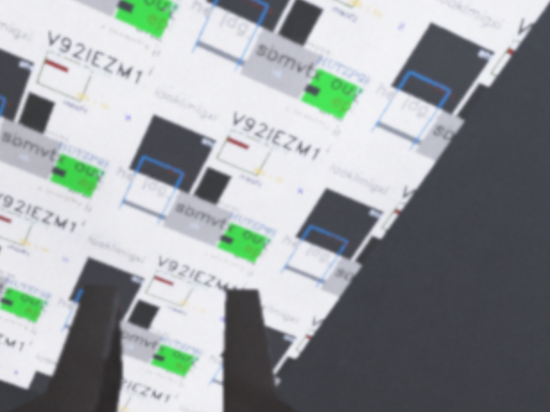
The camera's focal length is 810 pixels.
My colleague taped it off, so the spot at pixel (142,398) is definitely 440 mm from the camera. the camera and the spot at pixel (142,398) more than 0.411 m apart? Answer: Yep.
